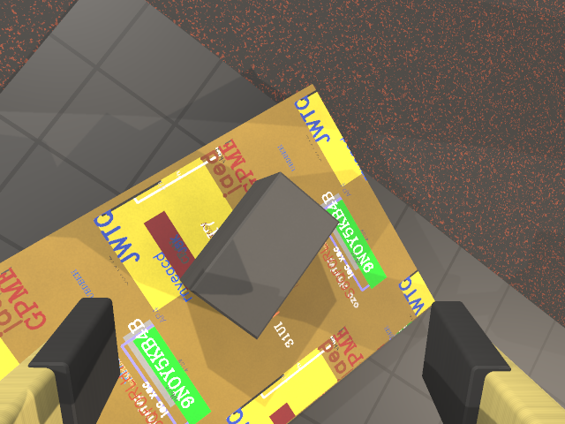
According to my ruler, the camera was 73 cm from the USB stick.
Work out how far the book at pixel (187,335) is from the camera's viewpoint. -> 20 cm
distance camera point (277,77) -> 24.2 cm
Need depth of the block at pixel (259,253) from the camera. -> 17.1 cm
